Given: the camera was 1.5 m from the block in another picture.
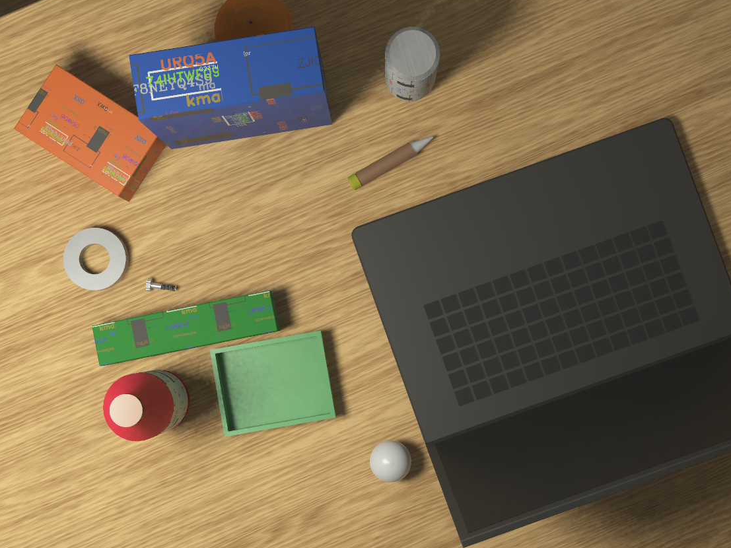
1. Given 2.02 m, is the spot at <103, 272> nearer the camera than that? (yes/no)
Yes
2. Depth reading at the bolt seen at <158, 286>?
About 1.57 m
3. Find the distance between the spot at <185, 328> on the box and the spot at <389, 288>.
About 0.21 m
